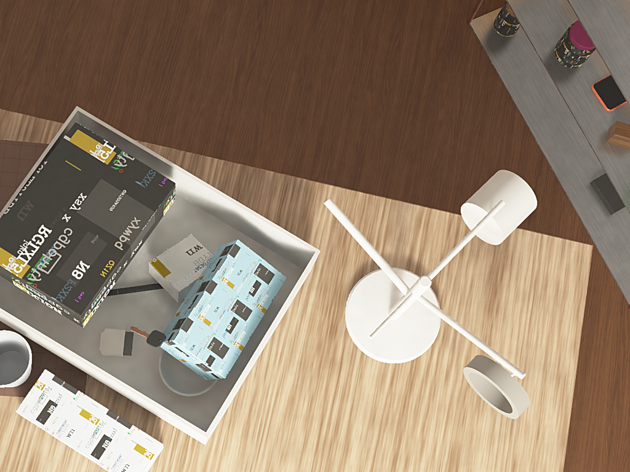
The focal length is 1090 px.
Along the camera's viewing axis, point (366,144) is 2.7 metres out.
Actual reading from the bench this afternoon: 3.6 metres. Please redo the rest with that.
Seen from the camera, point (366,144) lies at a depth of 3.6 metres.
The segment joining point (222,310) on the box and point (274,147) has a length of 1.6 metres.
